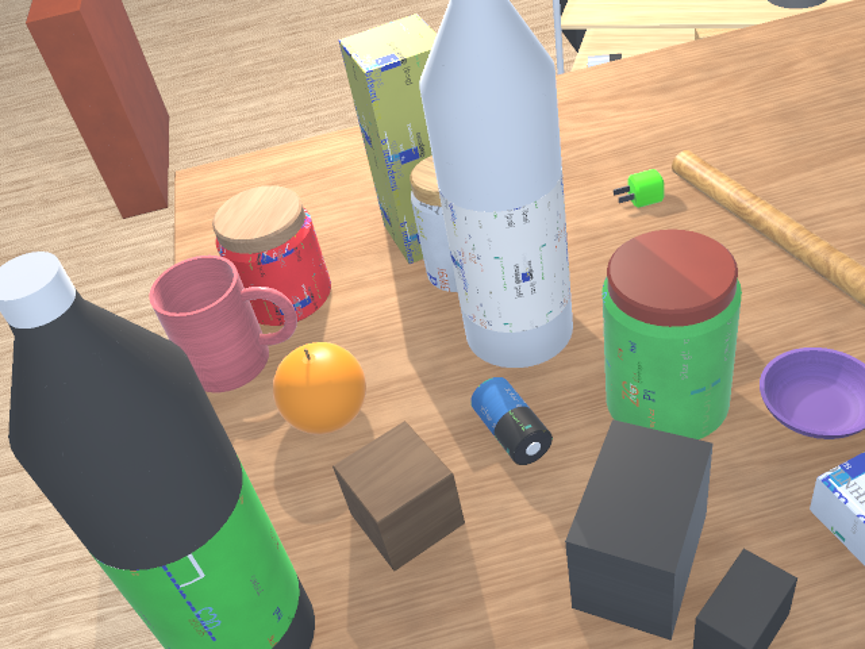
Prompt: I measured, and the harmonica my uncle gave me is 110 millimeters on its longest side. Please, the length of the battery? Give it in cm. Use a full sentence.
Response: The overall length of the battery works out to 6.7 cm.

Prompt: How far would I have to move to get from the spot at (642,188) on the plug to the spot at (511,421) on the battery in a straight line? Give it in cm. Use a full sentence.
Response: Measured in 3D, the distance from the spot at (642,188) on the plug to the spot at (511,421) on the battery is 29.2 cm.

